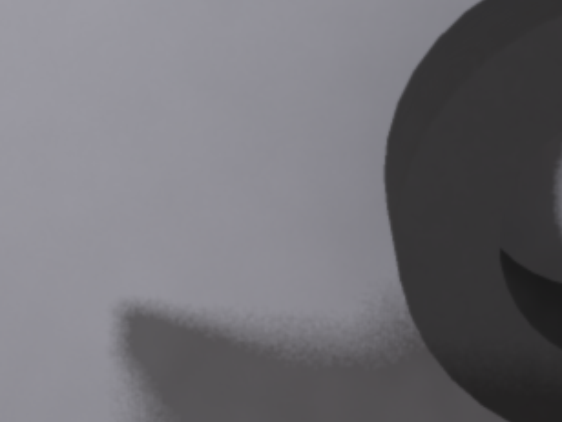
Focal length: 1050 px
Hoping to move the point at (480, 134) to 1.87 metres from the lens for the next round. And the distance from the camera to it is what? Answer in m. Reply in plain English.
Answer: Around 0.11 metres.
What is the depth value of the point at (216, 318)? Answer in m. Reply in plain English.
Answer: Looks like 0.142 metres.
